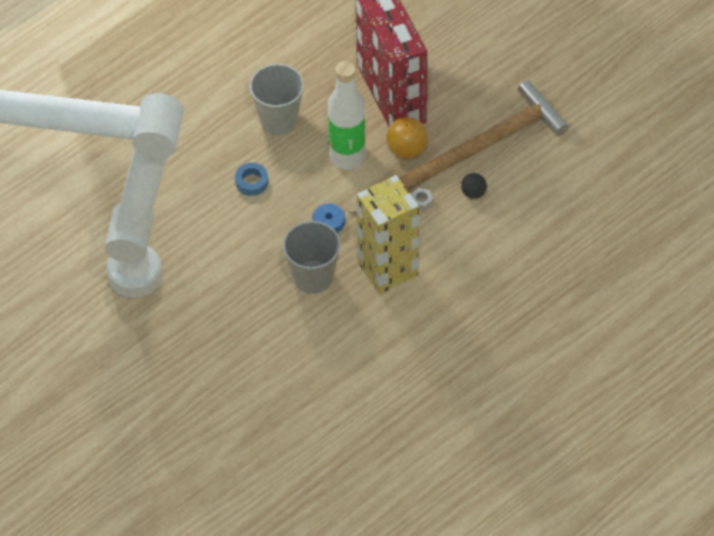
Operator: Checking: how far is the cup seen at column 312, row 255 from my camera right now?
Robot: 459 cm.
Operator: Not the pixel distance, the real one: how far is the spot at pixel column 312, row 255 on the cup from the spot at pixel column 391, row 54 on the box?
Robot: 34 cm.
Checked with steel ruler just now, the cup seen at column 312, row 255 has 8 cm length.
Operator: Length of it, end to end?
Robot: 8 cm.
